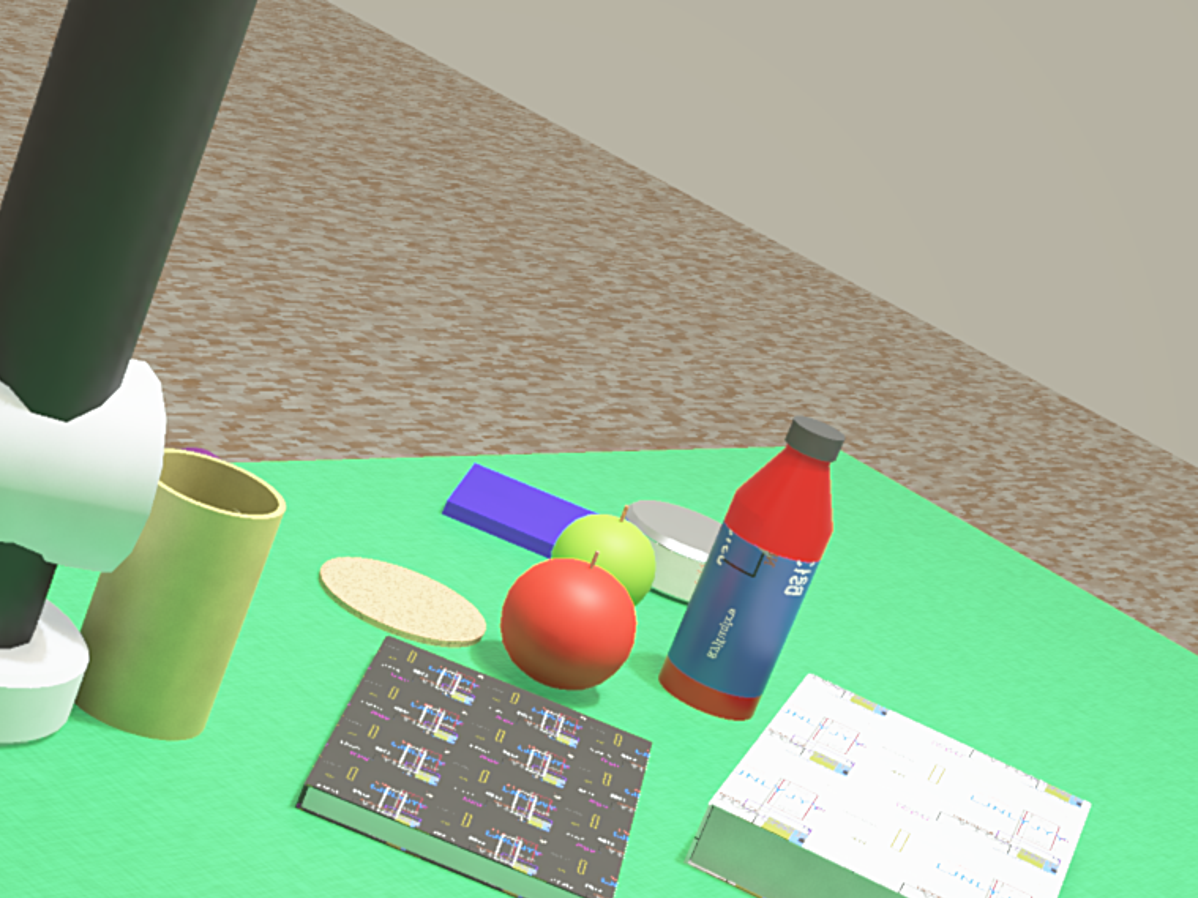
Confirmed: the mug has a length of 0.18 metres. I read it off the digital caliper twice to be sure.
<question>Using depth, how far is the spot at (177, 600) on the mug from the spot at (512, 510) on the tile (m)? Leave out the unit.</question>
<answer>0.7</answer>
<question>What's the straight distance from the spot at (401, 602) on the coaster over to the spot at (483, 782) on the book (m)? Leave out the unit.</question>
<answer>0.31</answer>
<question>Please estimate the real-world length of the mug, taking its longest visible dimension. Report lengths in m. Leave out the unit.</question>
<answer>0.18</answer>
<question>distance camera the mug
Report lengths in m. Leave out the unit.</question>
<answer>1.83</answer>
